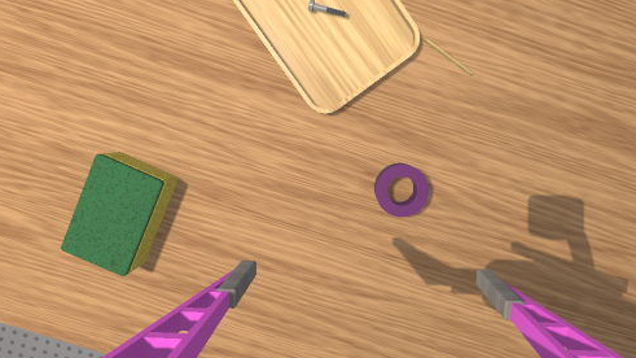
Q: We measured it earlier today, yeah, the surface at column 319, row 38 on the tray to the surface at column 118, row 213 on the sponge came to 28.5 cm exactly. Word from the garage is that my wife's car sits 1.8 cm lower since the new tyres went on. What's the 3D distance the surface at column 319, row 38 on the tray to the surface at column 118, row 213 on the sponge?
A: The Euclidean distance from the surface at column 319, row 38 on the tray to the surface at column 118, row 213 on the sponge measures 28.5 cm.
